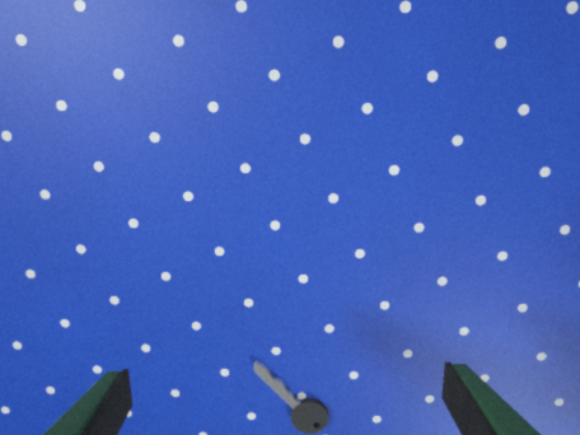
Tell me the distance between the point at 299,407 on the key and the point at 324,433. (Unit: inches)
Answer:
Roughly 1 inch.
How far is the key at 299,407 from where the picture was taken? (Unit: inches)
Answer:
Roughly 9.1 inches.
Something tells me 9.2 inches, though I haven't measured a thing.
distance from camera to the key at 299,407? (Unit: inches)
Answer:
Roughly 9.1 inches.
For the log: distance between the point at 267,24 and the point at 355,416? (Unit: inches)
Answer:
Roughly 8.1 inches.
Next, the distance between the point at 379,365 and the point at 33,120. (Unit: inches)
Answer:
Roughly 8.3 inches.
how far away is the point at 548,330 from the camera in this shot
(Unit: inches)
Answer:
Roughly 8.5 inches.
